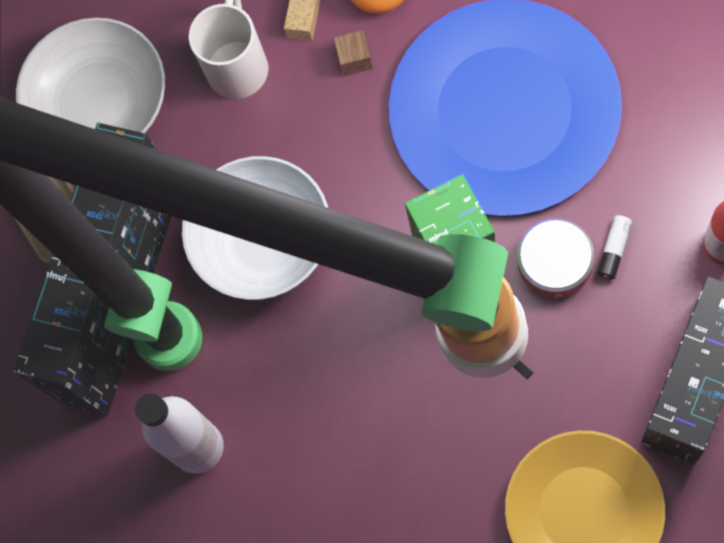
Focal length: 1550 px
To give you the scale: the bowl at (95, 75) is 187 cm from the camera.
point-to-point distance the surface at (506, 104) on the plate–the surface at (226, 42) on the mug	34 cm.
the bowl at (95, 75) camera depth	187 cm.
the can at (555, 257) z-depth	172 cm.
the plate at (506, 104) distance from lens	181 cm.
